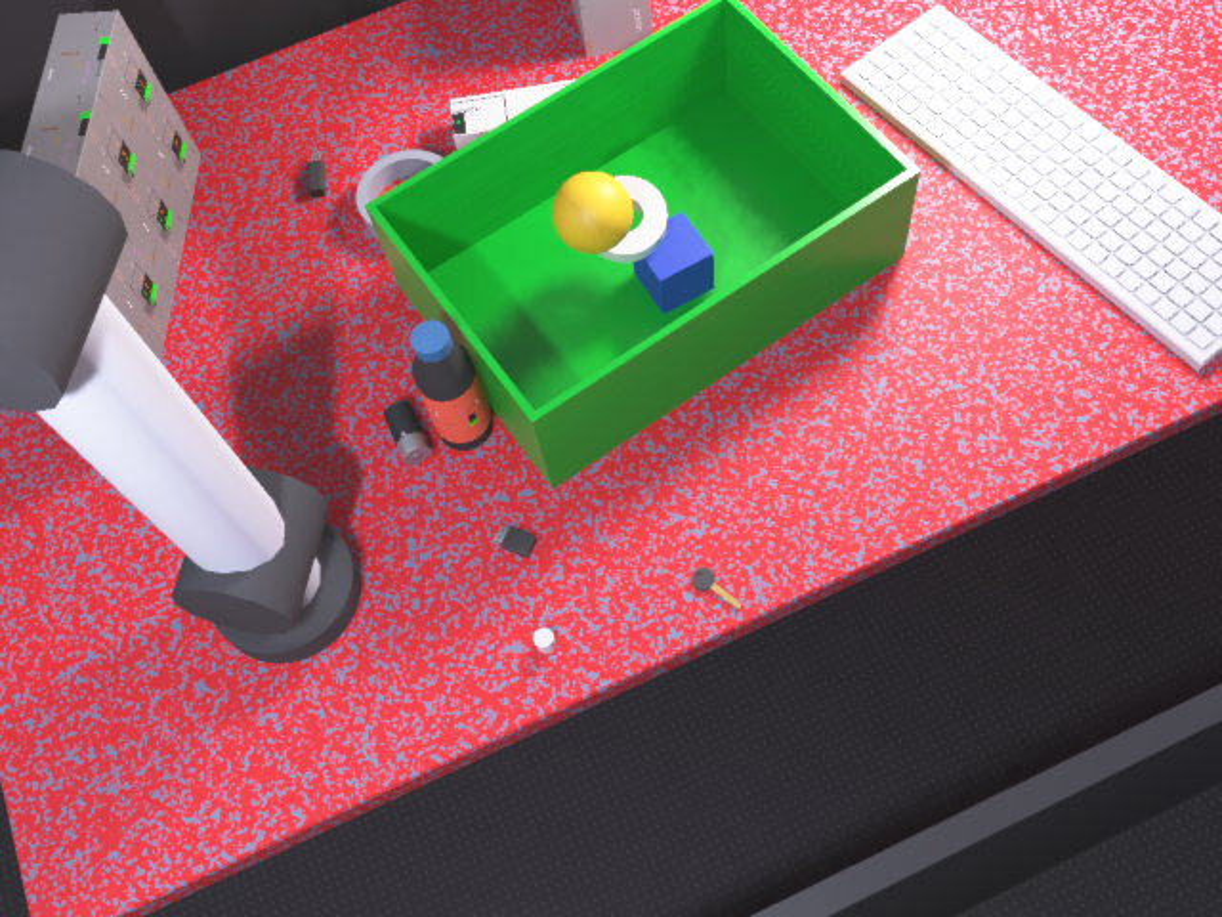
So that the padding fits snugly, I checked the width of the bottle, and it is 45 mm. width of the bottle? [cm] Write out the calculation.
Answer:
Physical size ≈ 4.5 cm (from the question)
There's nothing to calculate: the width is 4.5 cm.
